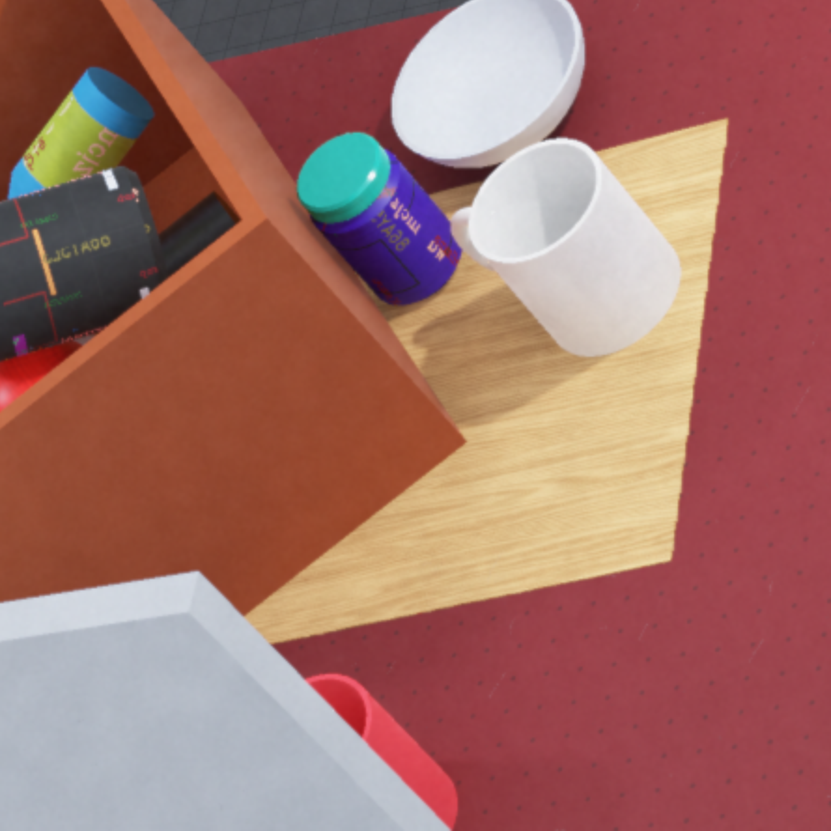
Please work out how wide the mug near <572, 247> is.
0.08 m

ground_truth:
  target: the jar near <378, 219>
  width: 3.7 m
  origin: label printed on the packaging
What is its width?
Roughly 0.06 m. The 3.7 m figure must have the wrong number or unit.

